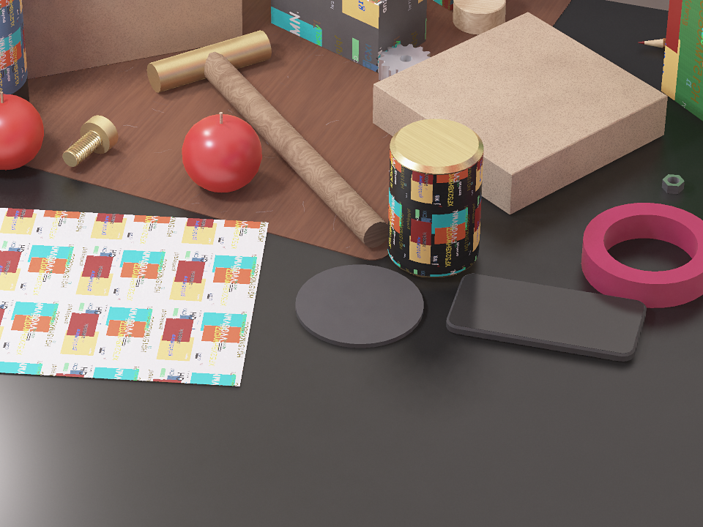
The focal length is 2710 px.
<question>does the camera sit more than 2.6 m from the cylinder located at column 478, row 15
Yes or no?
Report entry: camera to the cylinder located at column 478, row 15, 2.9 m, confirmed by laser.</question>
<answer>Yes.</answer>
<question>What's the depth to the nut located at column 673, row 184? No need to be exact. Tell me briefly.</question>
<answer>The depth is 2.7 m.</answer>
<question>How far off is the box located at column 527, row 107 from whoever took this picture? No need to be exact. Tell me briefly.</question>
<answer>It's 2.7 m away.</answer>
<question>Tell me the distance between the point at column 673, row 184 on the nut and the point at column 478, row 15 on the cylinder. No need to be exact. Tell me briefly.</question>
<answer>It comes to 0.3 m.</answer>
